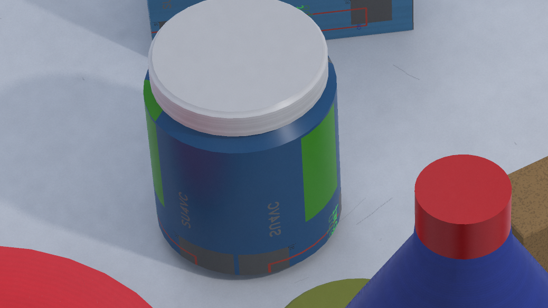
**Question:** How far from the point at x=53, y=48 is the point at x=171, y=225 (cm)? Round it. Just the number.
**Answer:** 16

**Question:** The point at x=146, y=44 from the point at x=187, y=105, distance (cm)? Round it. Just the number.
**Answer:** 19

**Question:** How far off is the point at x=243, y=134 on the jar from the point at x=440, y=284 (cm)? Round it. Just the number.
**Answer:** 33

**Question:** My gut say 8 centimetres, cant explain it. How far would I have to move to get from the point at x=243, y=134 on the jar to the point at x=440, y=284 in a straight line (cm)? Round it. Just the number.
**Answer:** 33

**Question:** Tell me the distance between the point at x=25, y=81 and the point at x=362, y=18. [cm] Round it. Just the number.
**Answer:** 17

